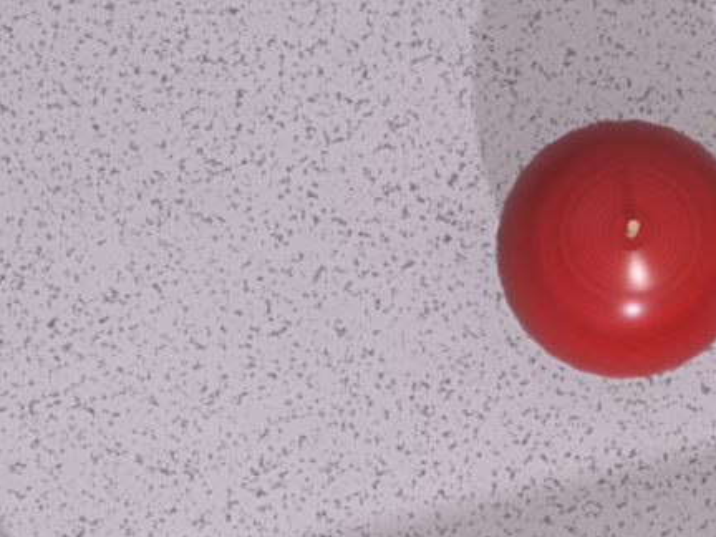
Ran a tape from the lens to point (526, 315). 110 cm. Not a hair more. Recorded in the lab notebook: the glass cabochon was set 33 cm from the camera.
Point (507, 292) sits 111 cm from the camera.
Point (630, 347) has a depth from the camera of 109 cm.
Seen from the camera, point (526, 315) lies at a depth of 110 cm.
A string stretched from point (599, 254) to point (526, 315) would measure 3 cm.
